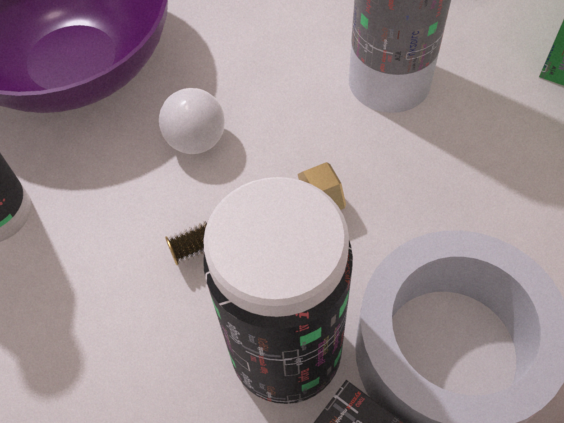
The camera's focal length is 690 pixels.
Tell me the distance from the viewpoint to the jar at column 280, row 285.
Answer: I'd estimate 265 mm.
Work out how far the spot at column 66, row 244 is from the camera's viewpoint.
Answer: It's roughly 441 mm from the lens.
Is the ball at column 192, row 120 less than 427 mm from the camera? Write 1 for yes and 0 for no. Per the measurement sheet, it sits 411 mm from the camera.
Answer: 1
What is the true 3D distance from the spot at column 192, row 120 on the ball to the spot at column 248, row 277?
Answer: I get 183 mm.
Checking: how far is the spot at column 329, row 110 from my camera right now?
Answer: The depth is 458 mm.
